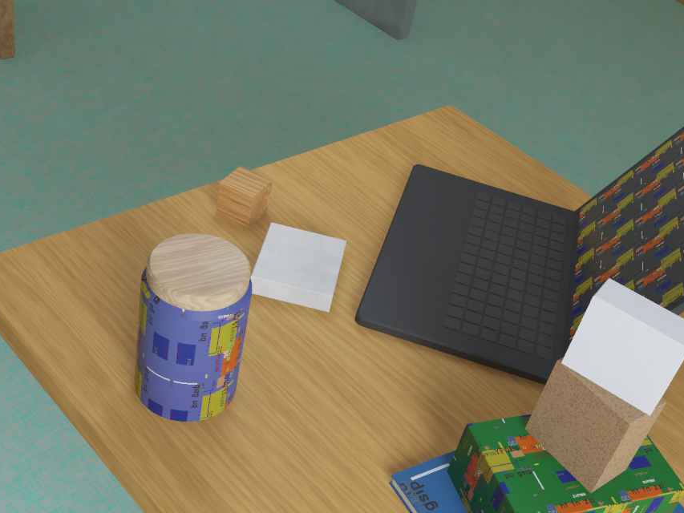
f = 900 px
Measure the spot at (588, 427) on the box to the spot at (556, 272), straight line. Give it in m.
0.355 metres
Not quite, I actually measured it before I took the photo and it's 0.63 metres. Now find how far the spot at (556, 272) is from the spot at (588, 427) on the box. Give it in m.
0.63 metres
